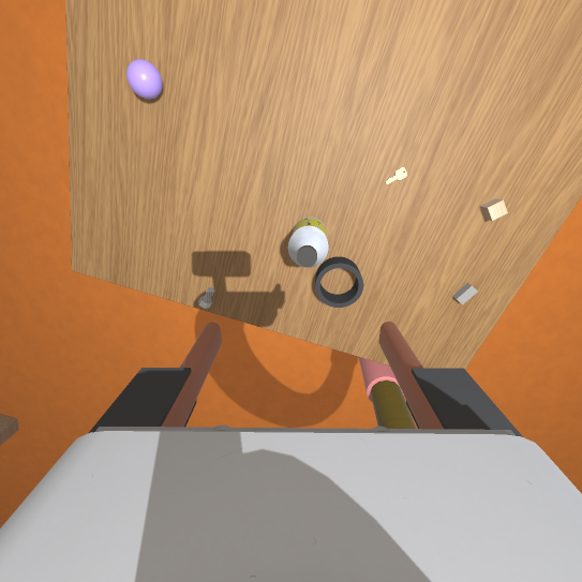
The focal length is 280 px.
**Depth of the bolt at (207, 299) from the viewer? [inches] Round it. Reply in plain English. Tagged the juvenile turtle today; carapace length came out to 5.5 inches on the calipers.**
Somewhere near 25 inches.

